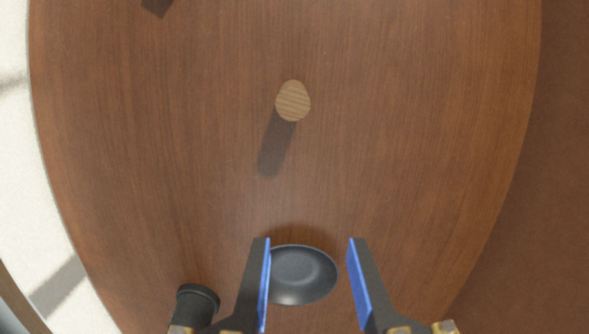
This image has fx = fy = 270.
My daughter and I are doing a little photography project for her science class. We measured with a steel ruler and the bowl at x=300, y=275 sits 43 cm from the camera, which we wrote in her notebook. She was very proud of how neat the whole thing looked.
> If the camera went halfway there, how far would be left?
21.5 cm
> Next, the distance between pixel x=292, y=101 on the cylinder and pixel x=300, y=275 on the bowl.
30.9 cm
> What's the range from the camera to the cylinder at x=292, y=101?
24 cm
